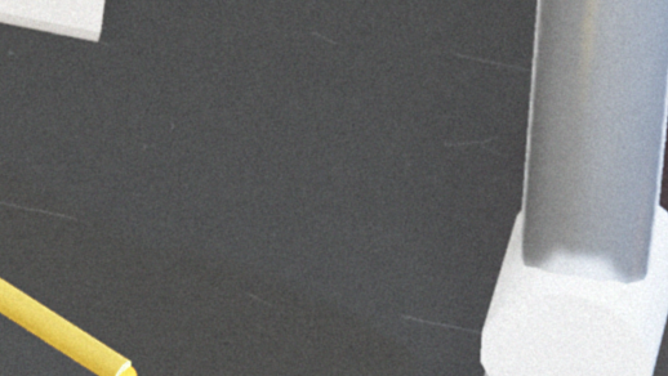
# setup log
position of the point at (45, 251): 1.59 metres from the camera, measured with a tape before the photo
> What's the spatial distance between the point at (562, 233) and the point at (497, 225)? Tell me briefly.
0.22 metres
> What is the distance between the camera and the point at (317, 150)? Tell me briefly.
1.67 metres.
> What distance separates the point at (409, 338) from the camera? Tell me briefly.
The camera is 1.6 metres from the point at (409, 338).
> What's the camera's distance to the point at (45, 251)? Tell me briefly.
You said it's 1.59 metres.
